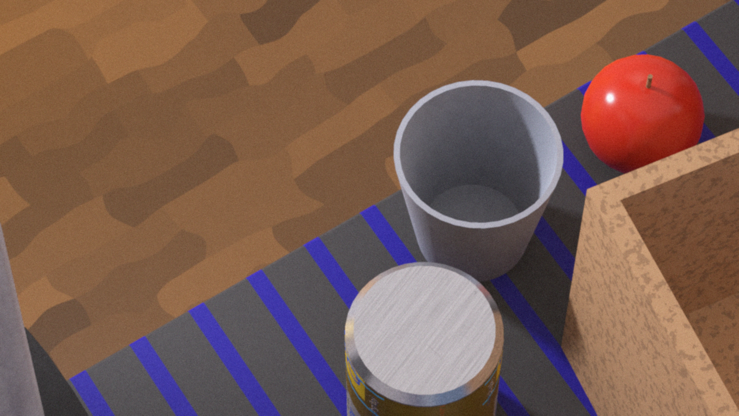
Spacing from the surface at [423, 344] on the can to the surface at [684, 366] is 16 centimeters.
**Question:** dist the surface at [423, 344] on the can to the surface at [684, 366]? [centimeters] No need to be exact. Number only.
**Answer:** 16

